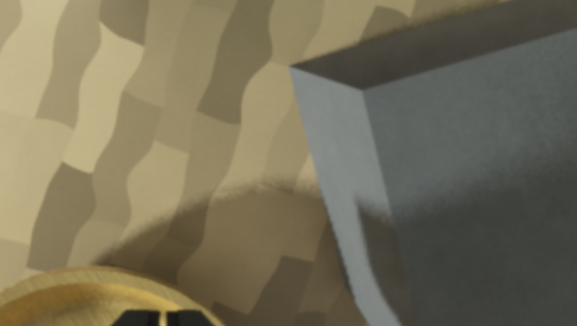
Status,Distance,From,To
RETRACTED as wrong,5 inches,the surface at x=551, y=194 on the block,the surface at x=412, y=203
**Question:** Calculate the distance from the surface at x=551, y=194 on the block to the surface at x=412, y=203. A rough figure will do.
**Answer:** 1 inch

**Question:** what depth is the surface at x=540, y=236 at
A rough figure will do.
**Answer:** 4 inches, roughly.

